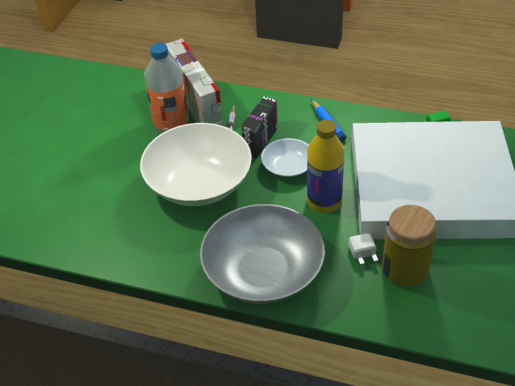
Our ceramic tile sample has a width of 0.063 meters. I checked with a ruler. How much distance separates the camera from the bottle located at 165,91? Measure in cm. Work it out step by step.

Actual size ≈ 6.5 cm
Endpoints: (146, 91), (183, 84)
Size in the image = sqrt((183 - 146)^2 + (91 - 84)^2) = 38 px
Focal length ≈ 780 px
Depth = focal length * actual size / size in the image = 780 * 6.5 / 38 = 133.4 cm
